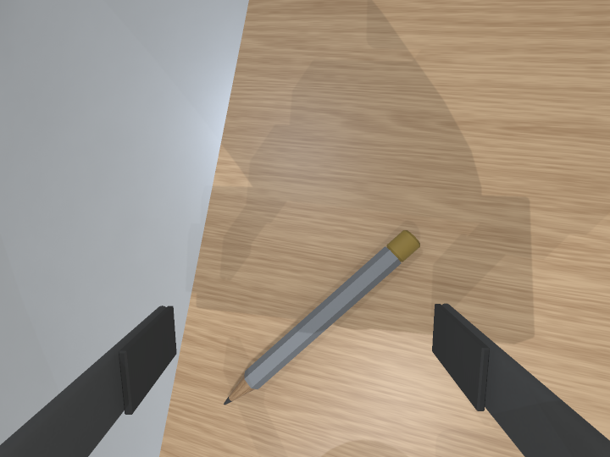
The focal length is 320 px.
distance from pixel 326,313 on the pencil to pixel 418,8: 160 mm
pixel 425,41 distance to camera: 159 mm
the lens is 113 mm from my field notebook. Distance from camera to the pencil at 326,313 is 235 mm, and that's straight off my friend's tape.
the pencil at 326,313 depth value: 235 mm
